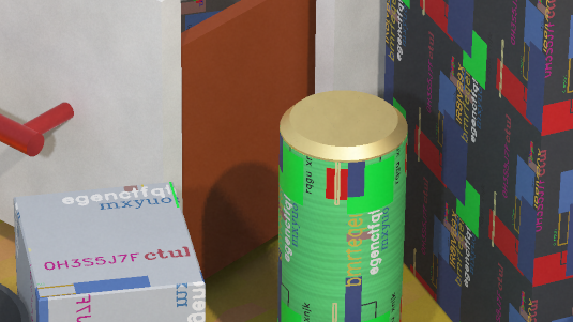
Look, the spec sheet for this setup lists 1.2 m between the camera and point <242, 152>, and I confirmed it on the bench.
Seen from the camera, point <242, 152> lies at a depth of 1.2 m.
